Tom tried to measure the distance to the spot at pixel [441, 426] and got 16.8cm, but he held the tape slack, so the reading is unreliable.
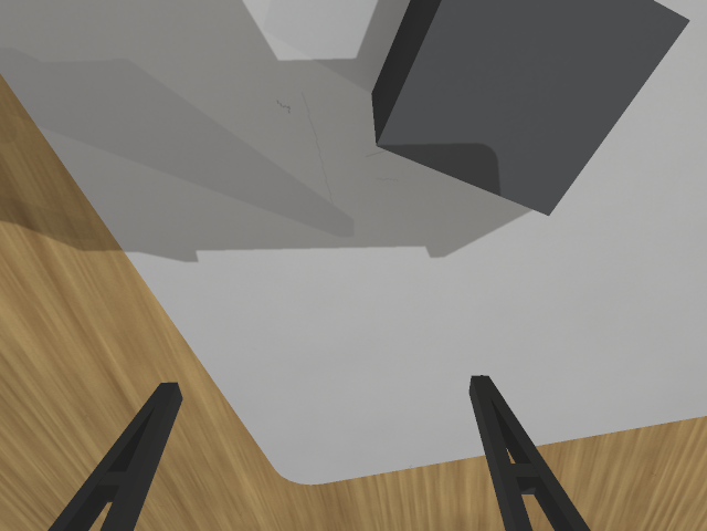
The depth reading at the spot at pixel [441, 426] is 19.4cm.
